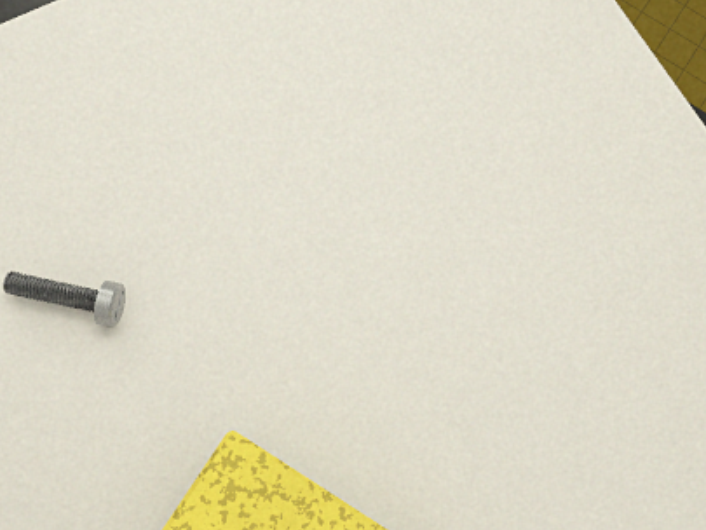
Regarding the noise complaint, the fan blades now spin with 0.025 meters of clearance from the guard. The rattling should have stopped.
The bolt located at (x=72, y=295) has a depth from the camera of 0.309 meters.
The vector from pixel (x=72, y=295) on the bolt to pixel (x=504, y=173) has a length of 0.201 meters.
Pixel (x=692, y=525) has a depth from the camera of 0.312 meters.
